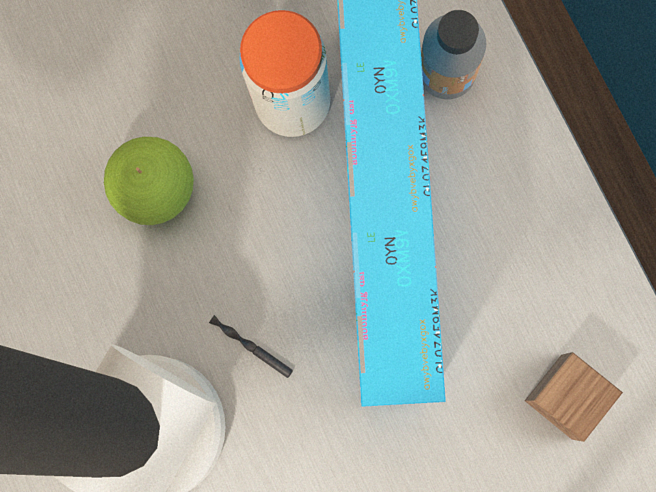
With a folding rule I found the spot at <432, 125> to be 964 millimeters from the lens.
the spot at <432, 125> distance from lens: 964 millimeters
